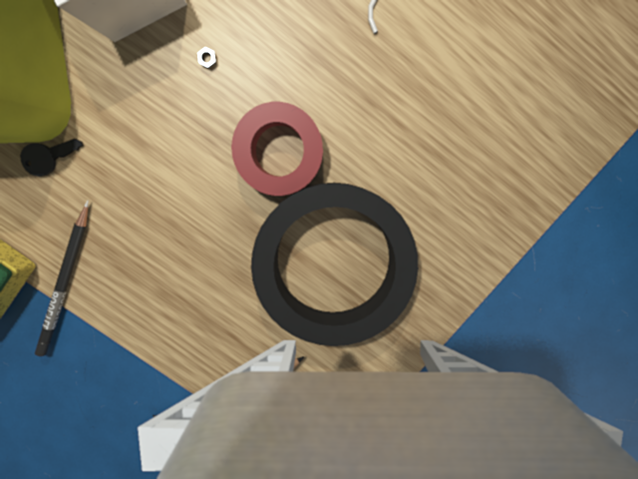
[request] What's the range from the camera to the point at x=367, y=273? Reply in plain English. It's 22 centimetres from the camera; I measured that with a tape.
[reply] Depth: 22 centimetres.
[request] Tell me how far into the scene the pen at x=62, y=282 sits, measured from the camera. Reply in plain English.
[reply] 21.6 centimetres from the camera.
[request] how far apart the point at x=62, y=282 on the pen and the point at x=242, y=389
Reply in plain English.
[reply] 20.4 centimetres
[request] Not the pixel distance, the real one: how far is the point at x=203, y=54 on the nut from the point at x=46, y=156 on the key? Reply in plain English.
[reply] Straight line: 10.5 centimetres.
